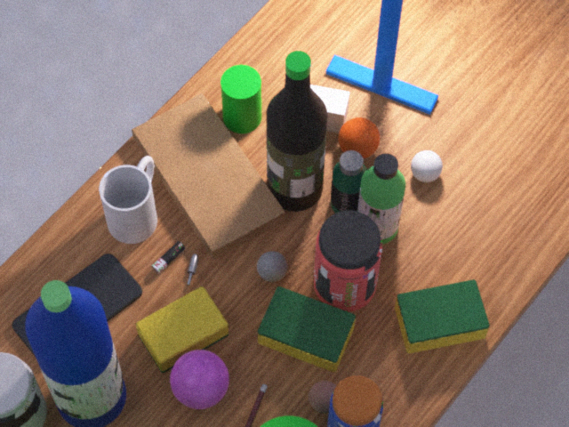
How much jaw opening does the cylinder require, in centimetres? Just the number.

5

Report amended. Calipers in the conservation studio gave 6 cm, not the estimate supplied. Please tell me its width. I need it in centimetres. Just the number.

6

